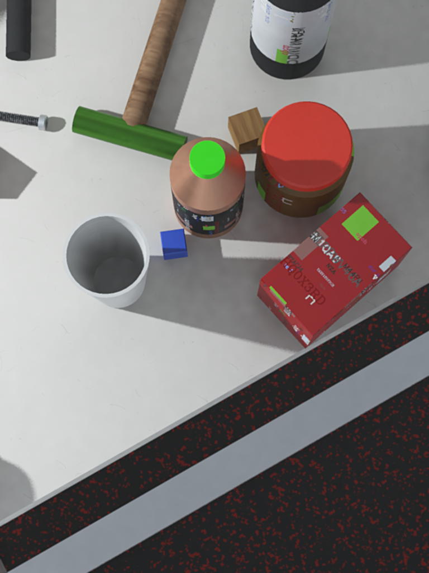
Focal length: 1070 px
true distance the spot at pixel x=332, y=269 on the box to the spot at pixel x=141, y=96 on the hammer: 26 centimetres
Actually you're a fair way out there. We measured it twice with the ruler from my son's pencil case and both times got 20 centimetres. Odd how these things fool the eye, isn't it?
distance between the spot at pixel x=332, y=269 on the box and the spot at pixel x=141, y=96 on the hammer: 20 centimetres
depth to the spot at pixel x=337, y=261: 73 centimetres
